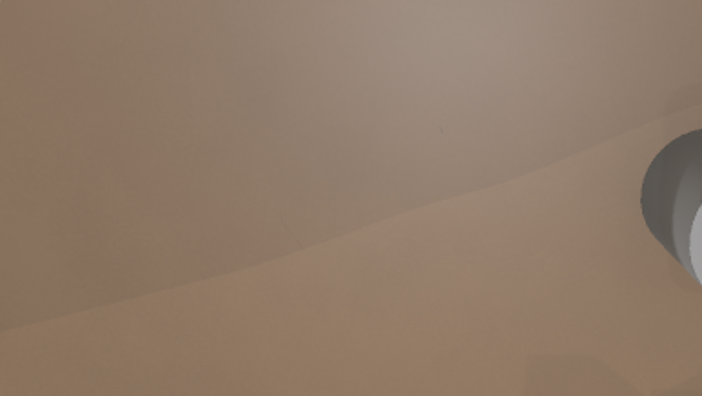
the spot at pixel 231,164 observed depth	7.8 inches
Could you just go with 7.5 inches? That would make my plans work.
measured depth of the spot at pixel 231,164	7.8 inches
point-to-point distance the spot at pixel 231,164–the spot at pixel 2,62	2 inches
